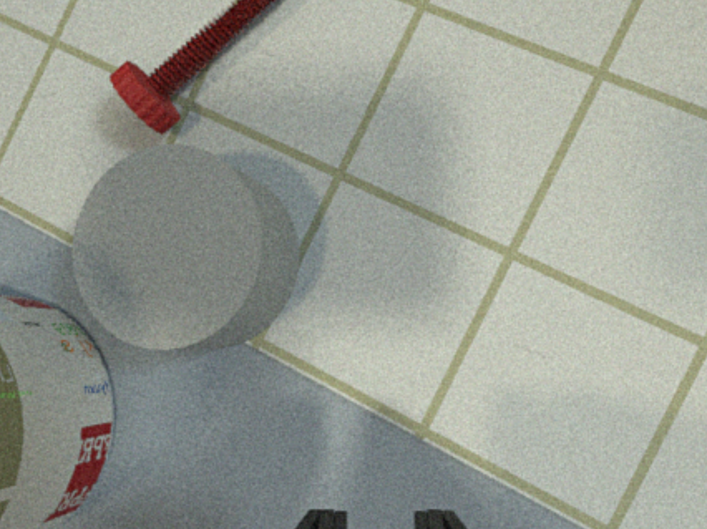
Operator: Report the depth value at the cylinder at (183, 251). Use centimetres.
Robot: 15.9 cm
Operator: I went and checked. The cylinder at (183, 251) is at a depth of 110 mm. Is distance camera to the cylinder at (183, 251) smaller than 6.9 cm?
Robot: nope
